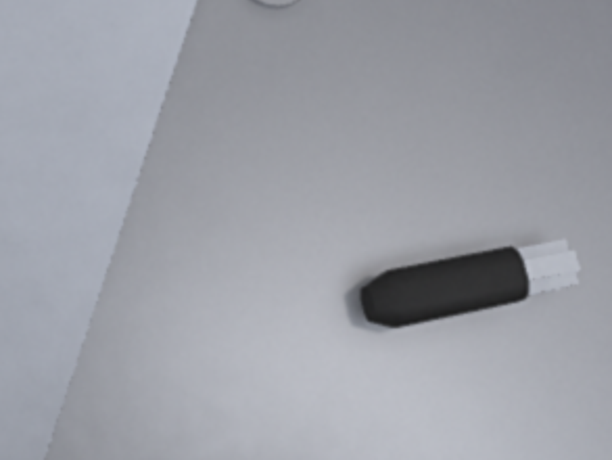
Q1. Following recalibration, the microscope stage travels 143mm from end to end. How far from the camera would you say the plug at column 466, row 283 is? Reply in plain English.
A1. The camera depth at the plug at column 466, row 283 is 181mm.

